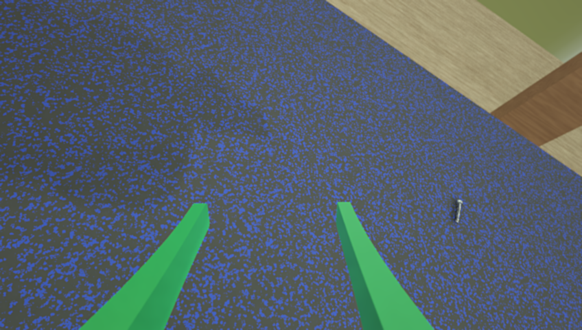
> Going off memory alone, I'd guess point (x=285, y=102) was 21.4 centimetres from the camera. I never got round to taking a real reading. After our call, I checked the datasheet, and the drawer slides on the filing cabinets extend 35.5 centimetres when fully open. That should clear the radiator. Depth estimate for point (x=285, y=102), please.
The depth at point (x=285, y=102) is 28.8 centimetres.
